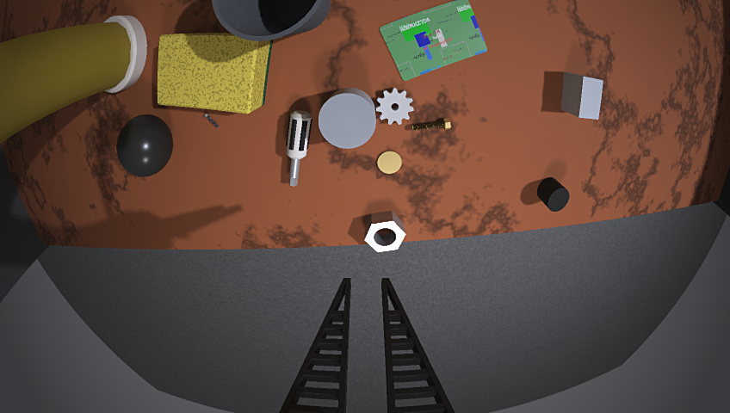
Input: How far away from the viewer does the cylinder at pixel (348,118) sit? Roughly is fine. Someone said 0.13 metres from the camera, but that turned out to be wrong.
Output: ~0.21 metres
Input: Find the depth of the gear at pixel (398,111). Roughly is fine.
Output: ~0.24 metres
